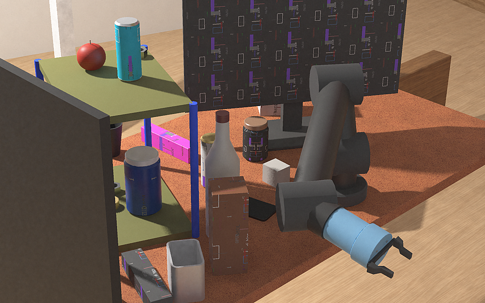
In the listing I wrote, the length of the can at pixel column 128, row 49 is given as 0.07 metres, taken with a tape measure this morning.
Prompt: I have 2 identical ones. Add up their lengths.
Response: Going by the figure you gave, it's 0.14 metres.

